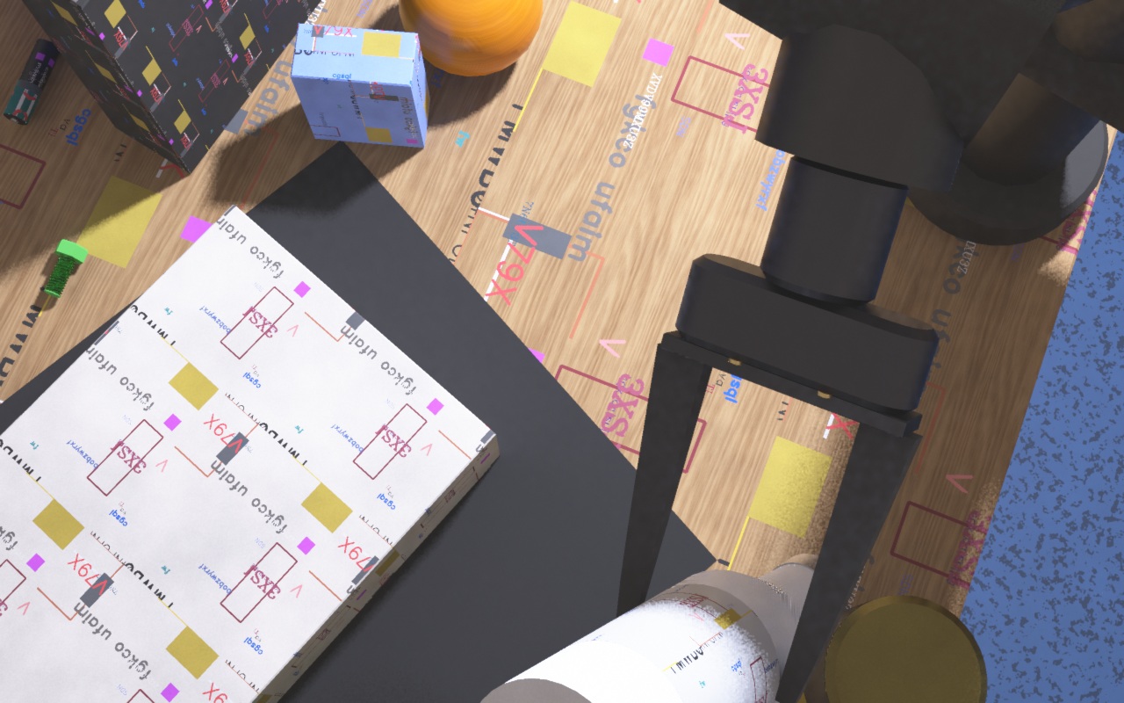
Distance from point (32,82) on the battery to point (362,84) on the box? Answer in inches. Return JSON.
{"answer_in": 8.4}
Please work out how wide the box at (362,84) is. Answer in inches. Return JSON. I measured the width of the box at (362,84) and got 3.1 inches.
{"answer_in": 3.1}
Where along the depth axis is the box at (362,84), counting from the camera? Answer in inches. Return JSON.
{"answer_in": 29.1}
